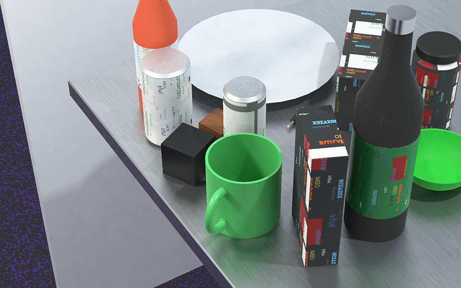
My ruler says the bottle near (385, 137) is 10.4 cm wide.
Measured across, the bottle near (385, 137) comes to 10.4 cm.
